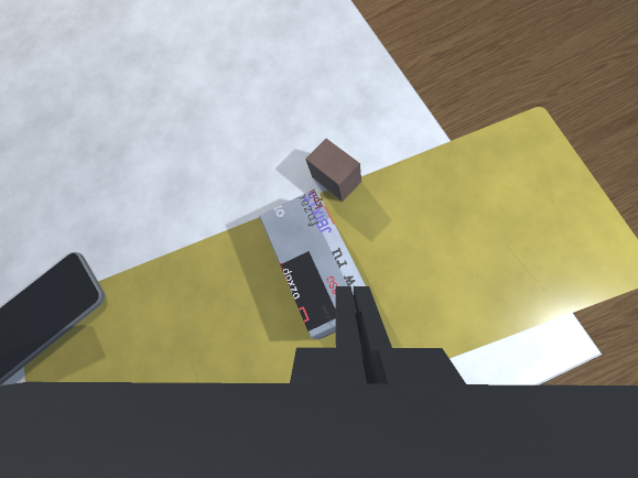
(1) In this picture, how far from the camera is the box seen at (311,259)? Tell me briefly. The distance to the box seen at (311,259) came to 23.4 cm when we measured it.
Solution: From what you told me, 23.4 cm.
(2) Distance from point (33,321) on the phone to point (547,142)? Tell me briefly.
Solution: It comes to 42.8 cm.
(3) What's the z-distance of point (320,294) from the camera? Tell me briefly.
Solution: The depth is 22.6 cm.
